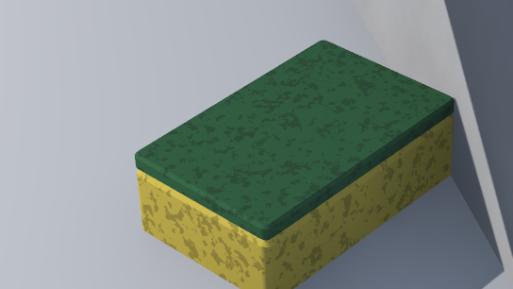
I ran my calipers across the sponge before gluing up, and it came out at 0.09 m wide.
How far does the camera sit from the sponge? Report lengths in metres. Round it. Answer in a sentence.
The depth is 0.63 m.
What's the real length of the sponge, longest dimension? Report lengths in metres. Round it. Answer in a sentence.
It's 0.13 m long.
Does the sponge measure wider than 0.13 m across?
no
